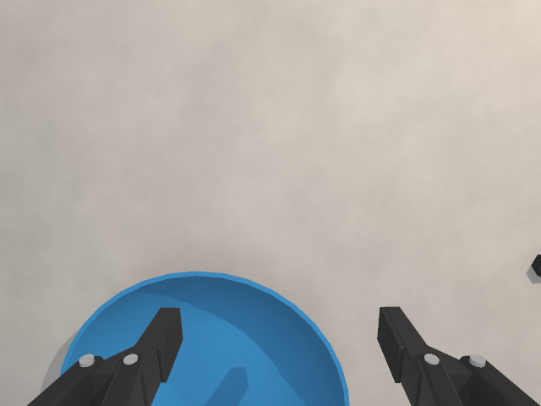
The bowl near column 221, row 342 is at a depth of 27.1 cm.
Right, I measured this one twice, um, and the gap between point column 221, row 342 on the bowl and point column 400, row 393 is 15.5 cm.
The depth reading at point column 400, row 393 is 29.2 cm.
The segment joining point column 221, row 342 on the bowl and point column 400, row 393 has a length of 15.5 cm.
